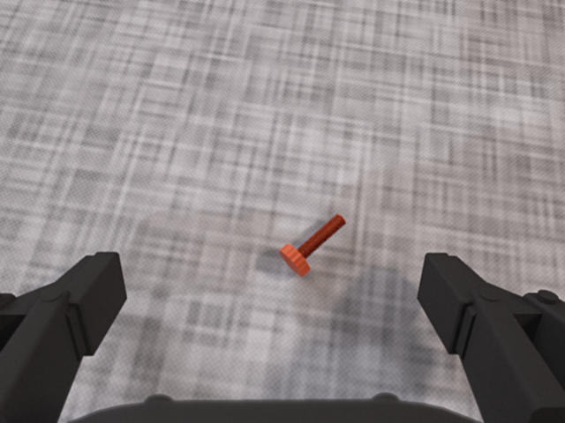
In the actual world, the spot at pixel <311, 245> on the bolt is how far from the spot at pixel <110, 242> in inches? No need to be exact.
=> 3 inches
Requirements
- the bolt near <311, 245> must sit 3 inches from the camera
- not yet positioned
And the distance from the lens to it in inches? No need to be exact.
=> 5 inches
